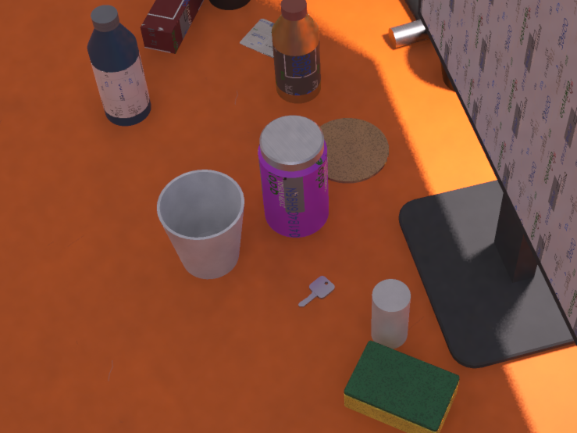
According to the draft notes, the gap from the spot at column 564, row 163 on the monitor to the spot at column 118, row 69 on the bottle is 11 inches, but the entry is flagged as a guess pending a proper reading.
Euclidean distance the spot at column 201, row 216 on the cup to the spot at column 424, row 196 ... 10 inches.
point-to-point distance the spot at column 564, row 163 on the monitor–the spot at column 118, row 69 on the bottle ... 22 inches.
